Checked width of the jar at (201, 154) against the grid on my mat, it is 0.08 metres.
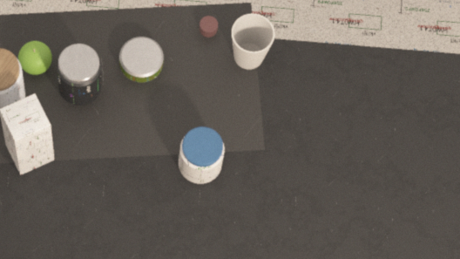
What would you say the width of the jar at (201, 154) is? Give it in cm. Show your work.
Real size ≈ 8.0 cm (your figure)
Answer: 8.0 cm
